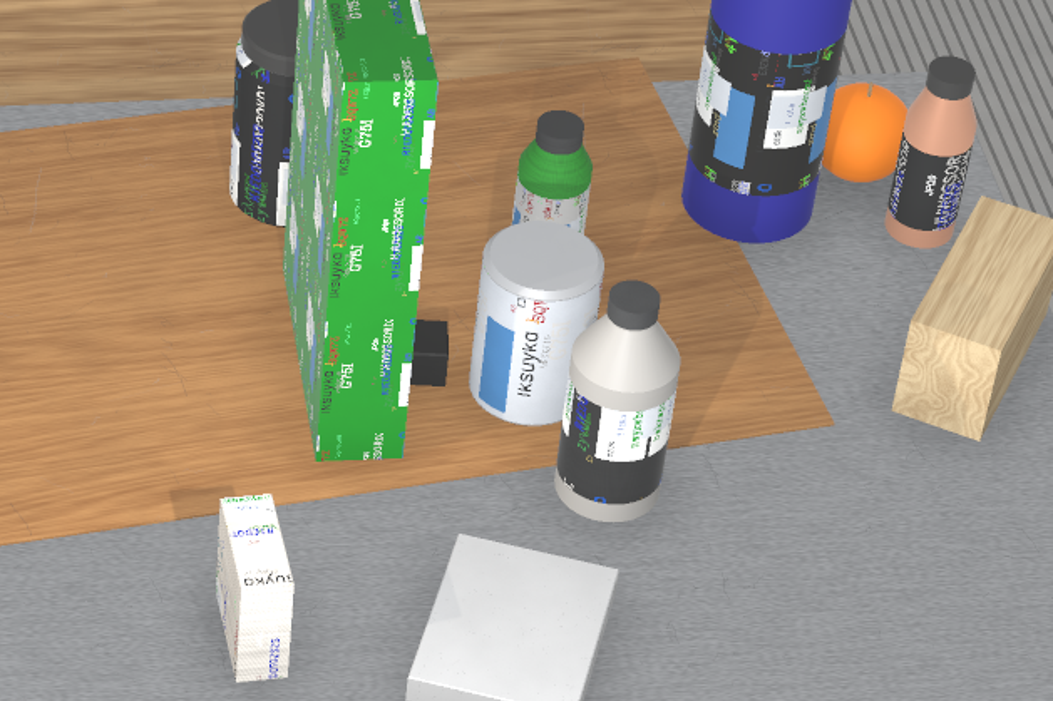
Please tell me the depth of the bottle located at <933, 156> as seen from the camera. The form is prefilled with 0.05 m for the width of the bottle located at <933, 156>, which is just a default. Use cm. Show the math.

Actual span ≈ 4.4 cm
Edges: (901, 145), (968, 159)
Span in pixels = √((968 − 901)² + (159 − 145)²) = 68 px
Focal length ≈ 3620 px
Depth = focal length × actual span ÷ span in pixels = 3620 × 4.4 ÷ 68 = 234.2 cm
